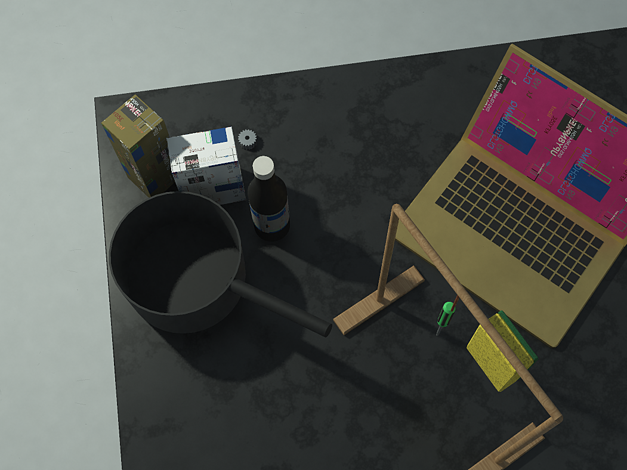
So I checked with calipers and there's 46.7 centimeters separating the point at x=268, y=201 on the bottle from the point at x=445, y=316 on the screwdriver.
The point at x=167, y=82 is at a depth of 349.5 centimeters.
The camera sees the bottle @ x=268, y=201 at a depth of 180.8 centimeters.
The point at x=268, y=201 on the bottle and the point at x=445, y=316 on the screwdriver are 46.7 centimeters apart.
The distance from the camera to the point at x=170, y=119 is 210.7 centimeters.
